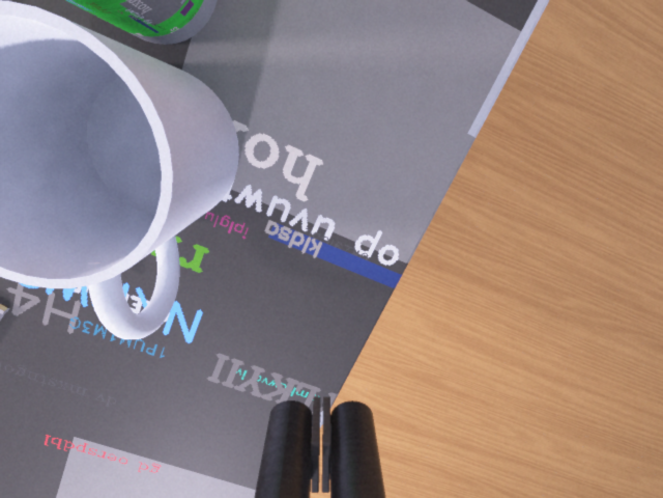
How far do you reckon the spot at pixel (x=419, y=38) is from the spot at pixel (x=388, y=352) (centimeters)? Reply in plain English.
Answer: I get 95.6 centimetres.
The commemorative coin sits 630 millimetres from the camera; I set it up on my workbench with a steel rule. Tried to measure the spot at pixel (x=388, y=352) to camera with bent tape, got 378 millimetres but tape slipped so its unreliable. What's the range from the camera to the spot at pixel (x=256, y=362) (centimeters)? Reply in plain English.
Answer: The camera is 22.5 centimetres from the spot at pixel (x=256, y=362).
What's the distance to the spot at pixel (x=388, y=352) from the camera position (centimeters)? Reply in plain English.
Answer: Its depth is about 103.6 centimetres.
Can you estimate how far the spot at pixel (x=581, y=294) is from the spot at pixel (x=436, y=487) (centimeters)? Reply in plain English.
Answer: Approximately 76.8 centimetres.
